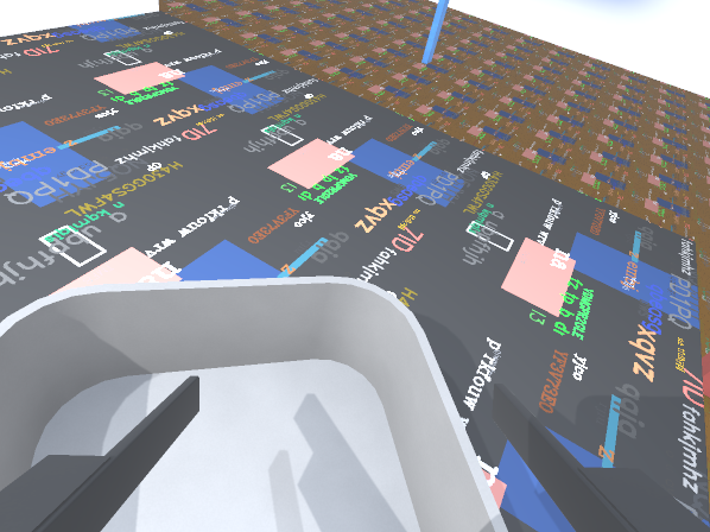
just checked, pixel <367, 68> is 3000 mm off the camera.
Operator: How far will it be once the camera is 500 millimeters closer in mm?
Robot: 2500 millimeters.
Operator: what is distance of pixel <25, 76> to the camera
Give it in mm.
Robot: 463 millimeters.
